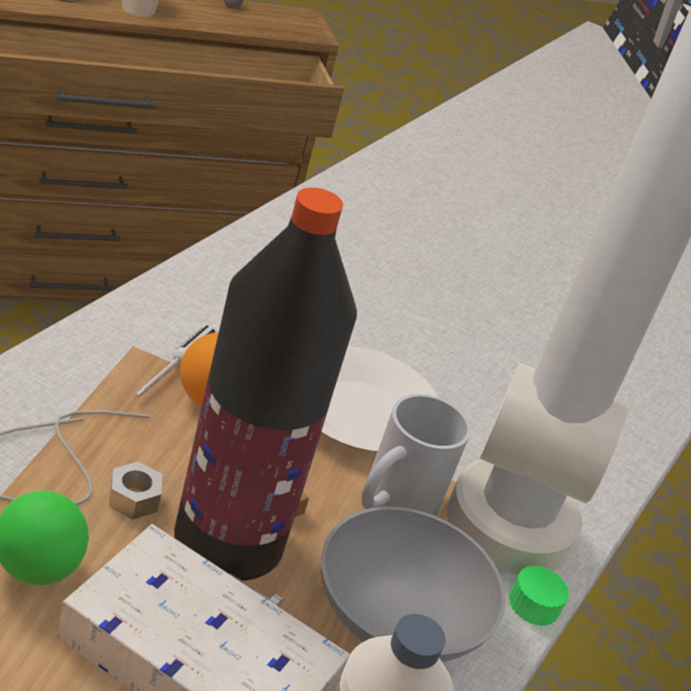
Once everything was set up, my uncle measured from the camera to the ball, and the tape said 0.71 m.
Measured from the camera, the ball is 0.71 m away.
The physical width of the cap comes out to 0.035 m.
